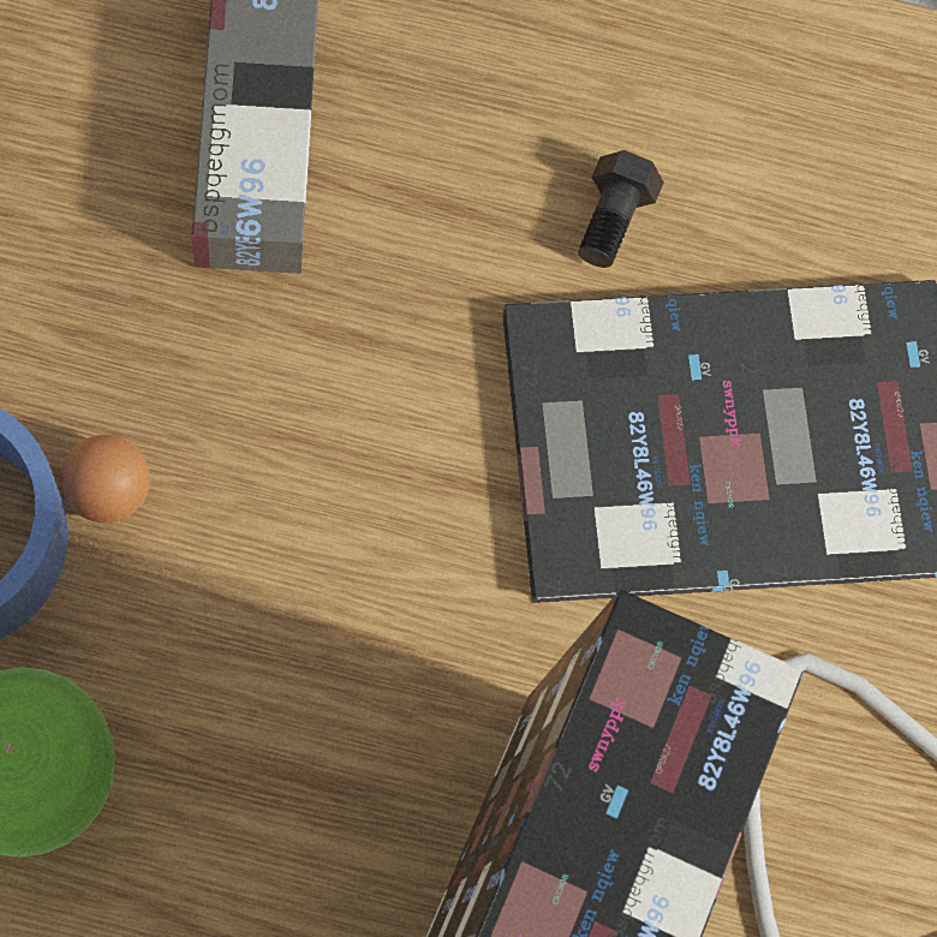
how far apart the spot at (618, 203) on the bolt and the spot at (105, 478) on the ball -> Approx. 241 mm
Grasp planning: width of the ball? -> Approx. 34 mm
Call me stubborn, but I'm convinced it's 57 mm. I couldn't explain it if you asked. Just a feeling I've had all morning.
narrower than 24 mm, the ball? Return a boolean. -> False
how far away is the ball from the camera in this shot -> Approx. 751 mm
